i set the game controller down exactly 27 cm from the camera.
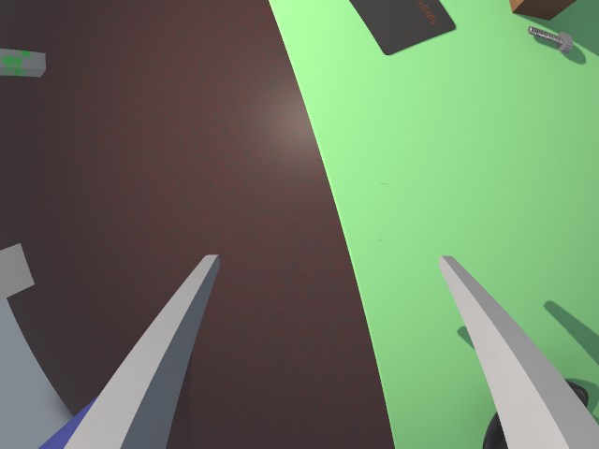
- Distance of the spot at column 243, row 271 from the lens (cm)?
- About 103.4 centimeters
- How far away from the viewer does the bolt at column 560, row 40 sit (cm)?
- About 10.5 centimeters
